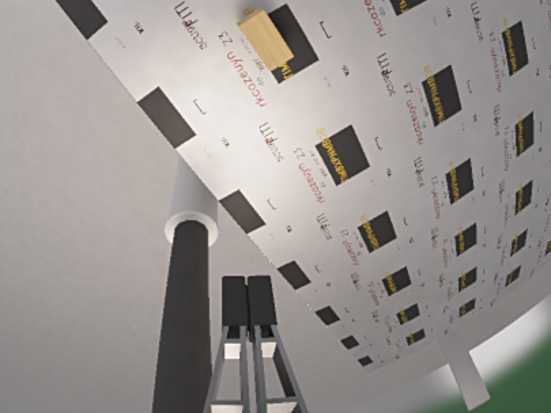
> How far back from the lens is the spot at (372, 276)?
706 mm
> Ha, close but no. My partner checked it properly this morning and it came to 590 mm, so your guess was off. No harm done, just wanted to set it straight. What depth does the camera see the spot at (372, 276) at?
590 mm
